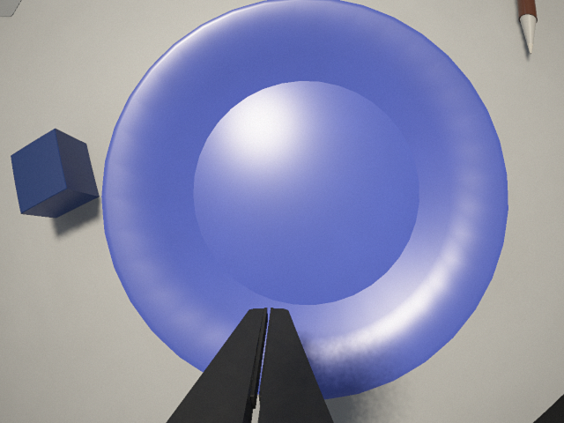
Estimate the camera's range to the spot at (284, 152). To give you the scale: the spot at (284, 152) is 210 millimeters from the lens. 210 millimeters
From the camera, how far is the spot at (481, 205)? 189 millimeters
